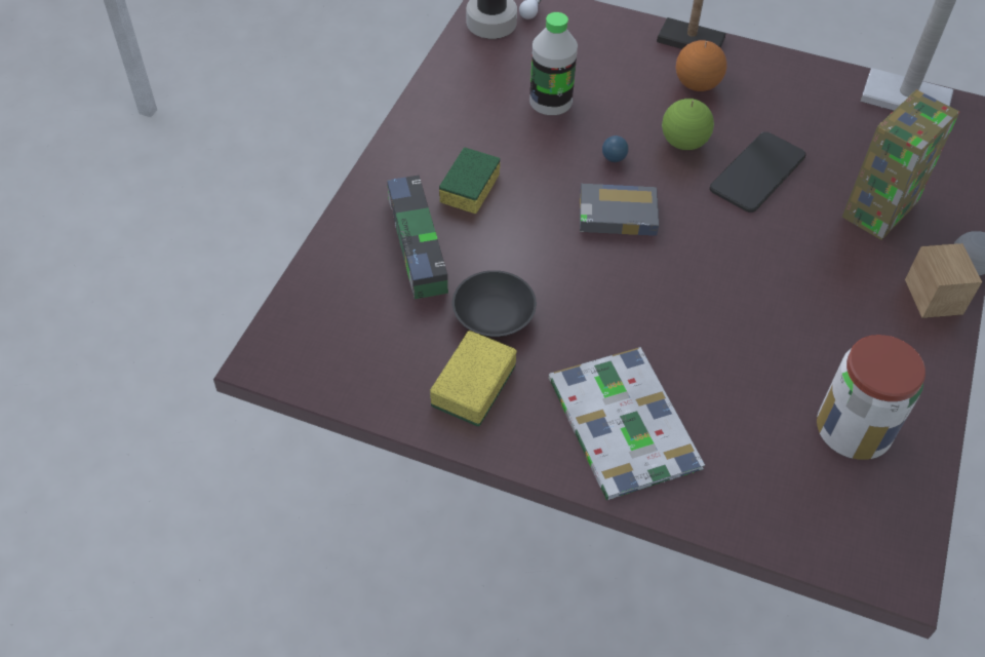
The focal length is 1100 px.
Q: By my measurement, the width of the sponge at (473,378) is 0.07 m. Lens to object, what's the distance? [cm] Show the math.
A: Actual size ≈ 7.0 cm (given)
Opposite edges: (447, 362), (499, 393)
Size in pixels = √((499 - 447)² + (393 - 362)²) = 61 px
Distance = focal length × actual size / size in pixels = 1100 × 7.0 / 61 = 126.2 cm
